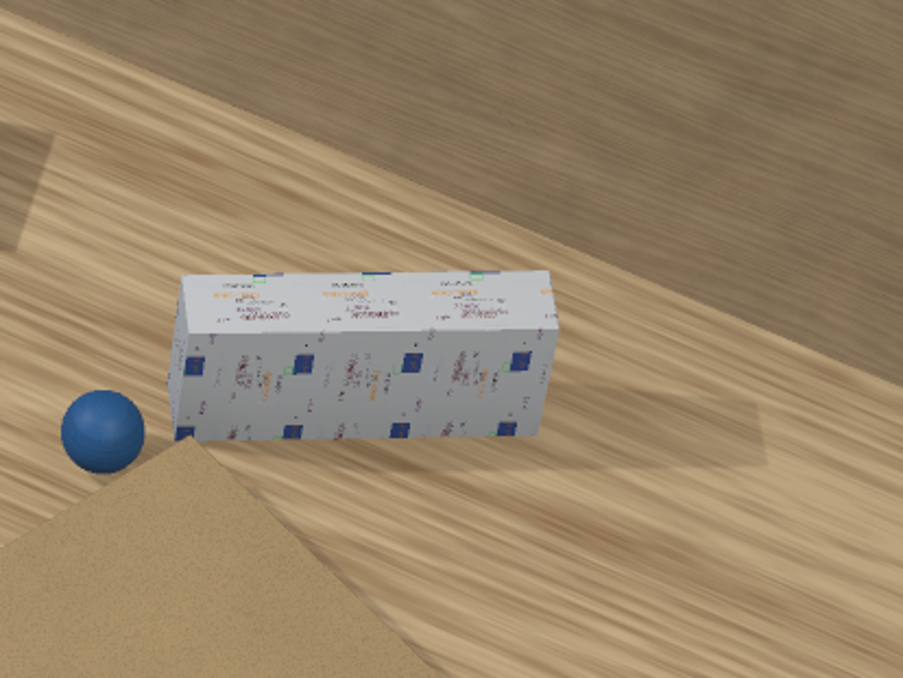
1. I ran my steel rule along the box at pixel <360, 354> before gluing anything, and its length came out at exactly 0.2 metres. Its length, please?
0.2 metres.
